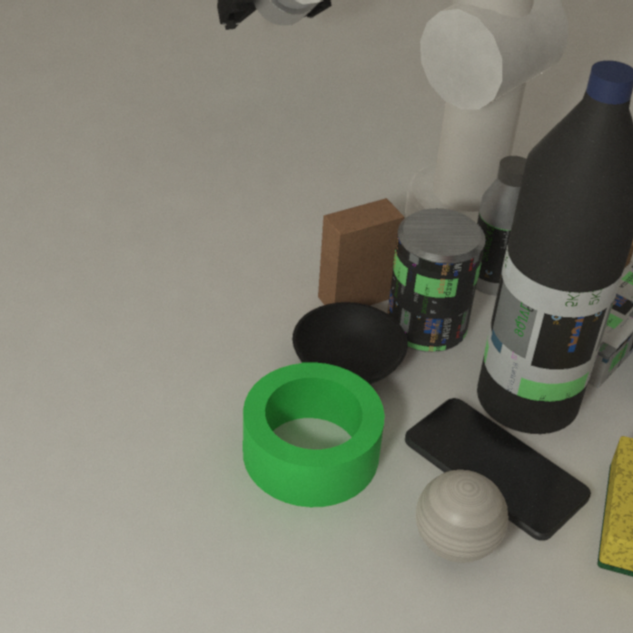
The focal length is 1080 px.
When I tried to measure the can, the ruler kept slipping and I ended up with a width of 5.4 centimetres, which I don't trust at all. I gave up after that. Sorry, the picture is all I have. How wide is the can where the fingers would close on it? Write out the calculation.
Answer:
Distance ≈ 92.1 cm
Edge pixels: (392, 273), (475, 286)
Size in pixels = √((475 − 392)² + (286 − 273)²) = 84 px
Physical size = distance × size in pixels / focal length = 92.1 × 84 / 1080 = 7.2 cm
